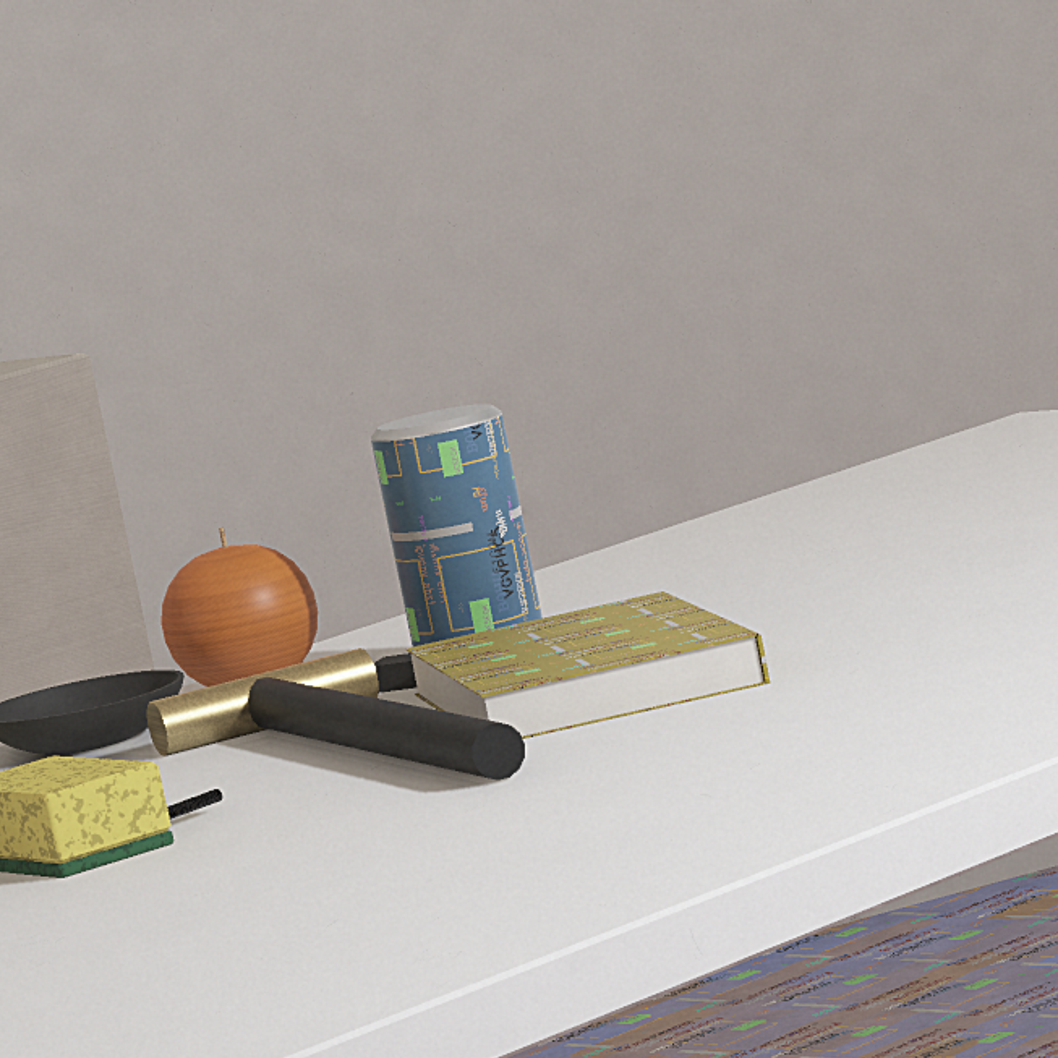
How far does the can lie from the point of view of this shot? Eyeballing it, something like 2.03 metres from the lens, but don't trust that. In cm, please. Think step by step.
True span ≈ 6.4 cm
Edge pixels: (391, 535), (520, 509)
Span in pixels = √((520 − 391)² + (535 − 509)²) = 132 px
Focal length ≈ 5300 px
Distance from the camera = focal length × true span ÷ span in pixels = 5300 × 6.4 ÷ 132 = 257.0 cm
